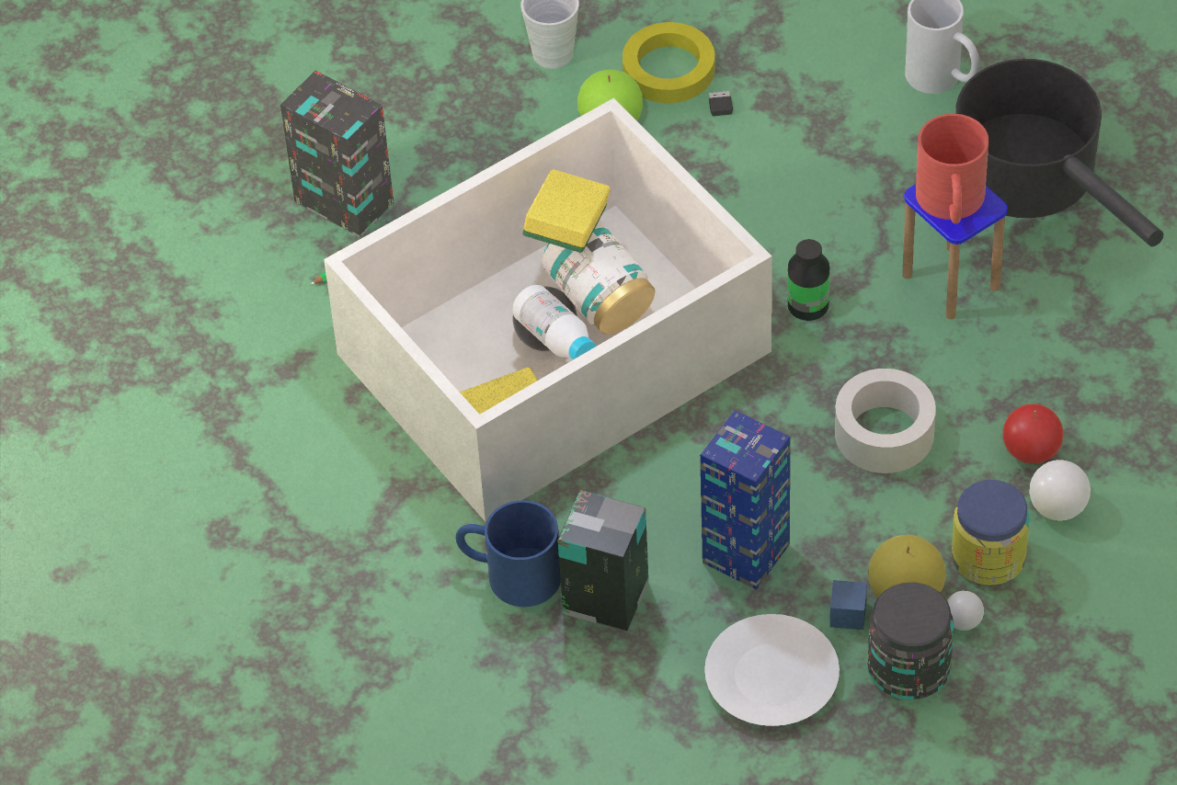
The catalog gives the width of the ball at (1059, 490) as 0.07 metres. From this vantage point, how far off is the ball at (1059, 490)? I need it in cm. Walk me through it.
Actual size = 7.0 cm (as stated)
Edge pixels: (1038, 511), (1081, 469)
Apparent size = sqrt((1081 - 1038)^2 + (511 - 469)^2) = 60 px
Focal length ≈ 3820 px
Distance = focal length * actual size / apparent size = 3820 * 7.0 / 60 = 445.7 cm
